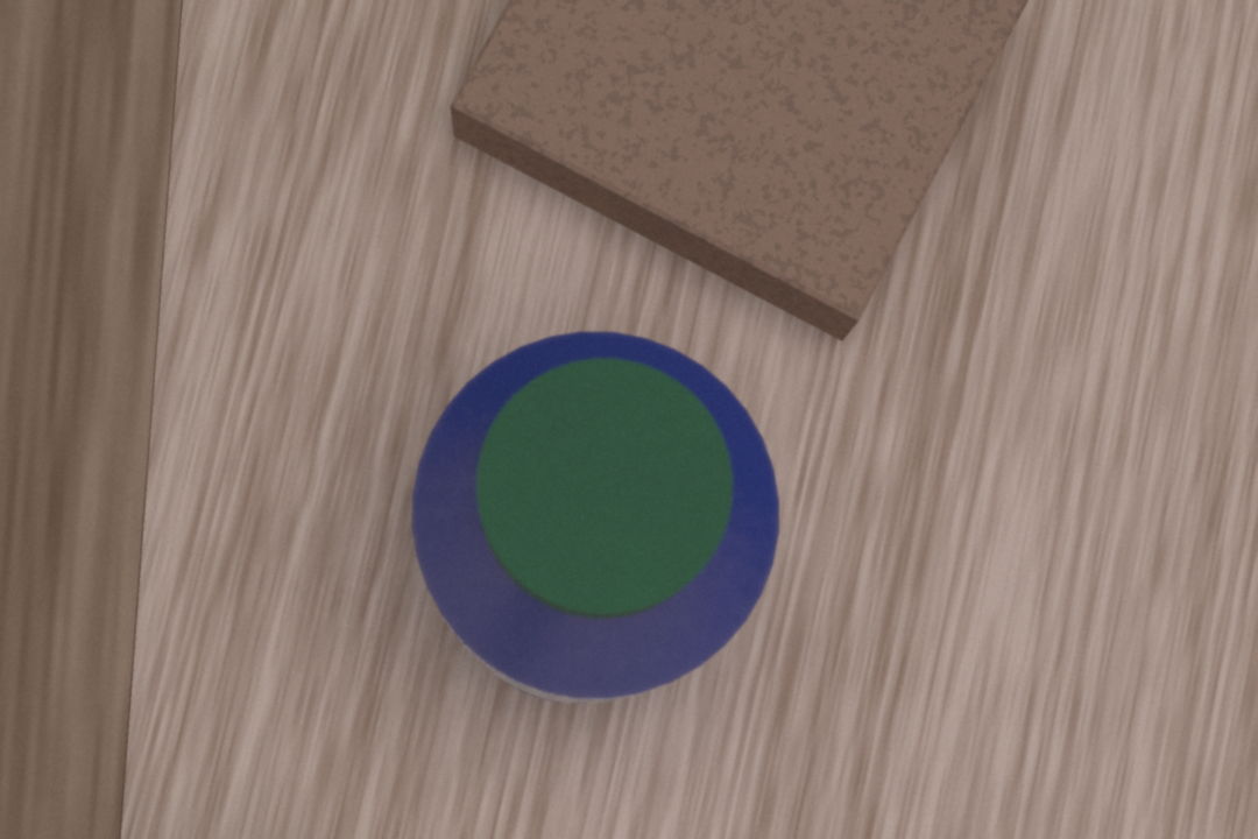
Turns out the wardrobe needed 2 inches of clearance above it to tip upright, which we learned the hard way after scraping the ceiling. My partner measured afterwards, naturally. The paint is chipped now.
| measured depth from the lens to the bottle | 11 inches. |
